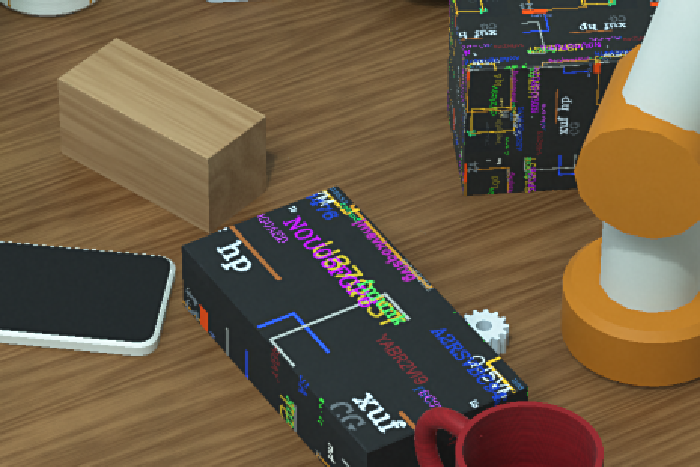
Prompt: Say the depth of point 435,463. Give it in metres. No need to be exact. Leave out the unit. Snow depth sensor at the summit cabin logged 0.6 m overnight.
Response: 2

